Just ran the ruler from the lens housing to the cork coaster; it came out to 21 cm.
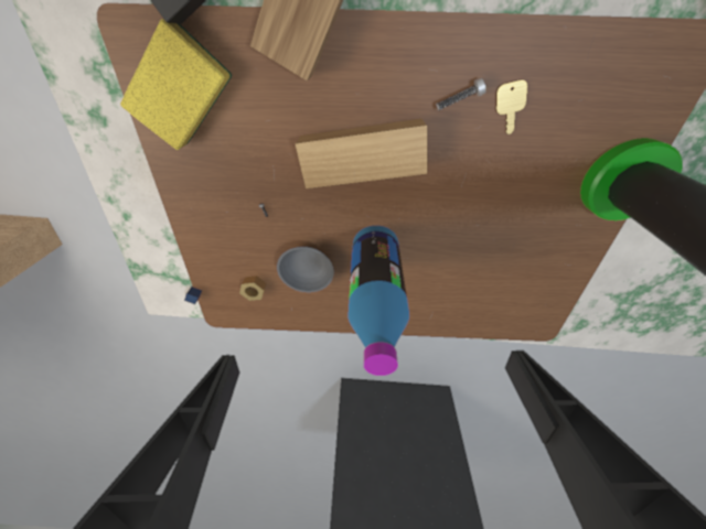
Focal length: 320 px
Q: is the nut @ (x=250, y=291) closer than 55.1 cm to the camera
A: yep
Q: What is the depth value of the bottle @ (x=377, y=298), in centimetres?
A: Roughly 29.9 cm.
